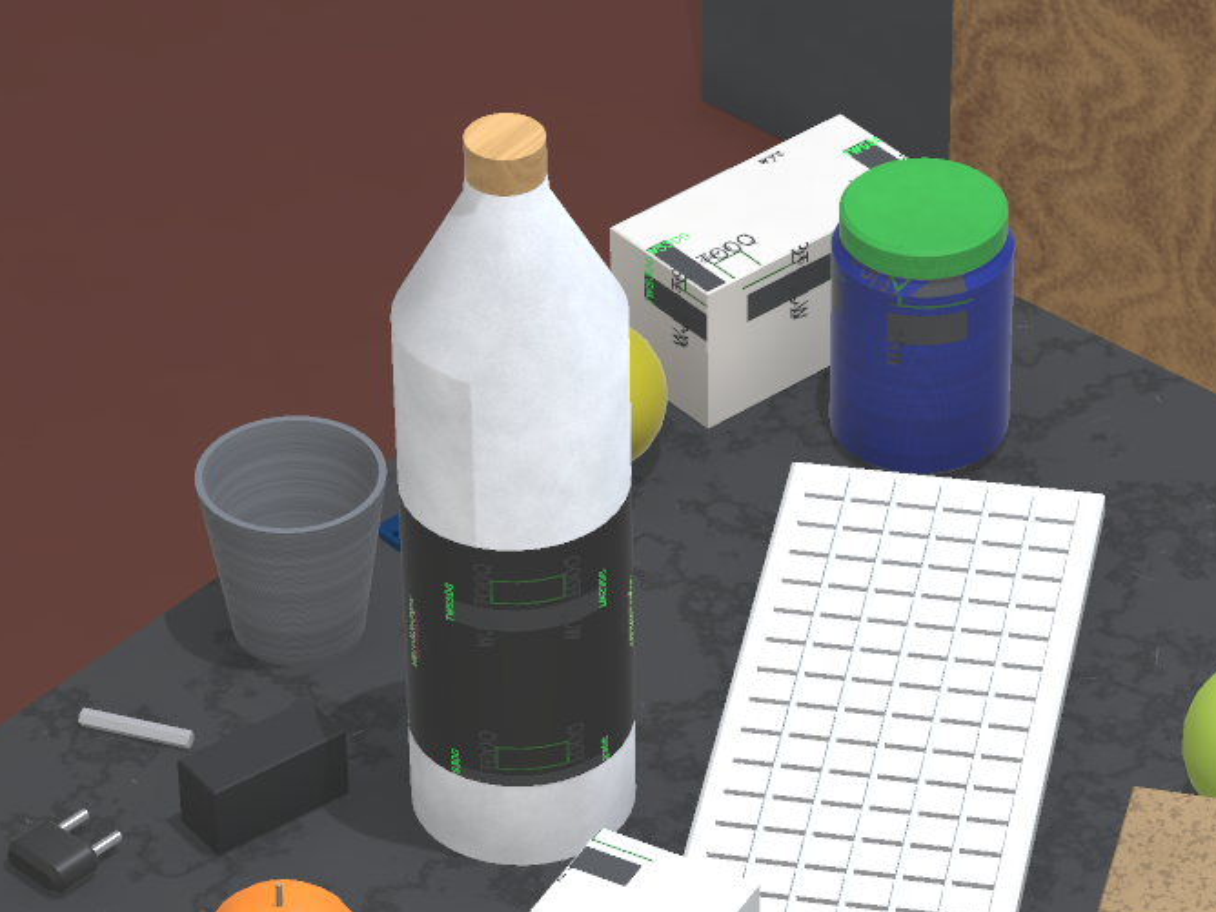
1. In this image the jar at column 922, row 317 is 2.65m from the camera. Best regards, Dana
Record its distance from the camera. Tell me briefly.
Based on your figure, 2.65m.
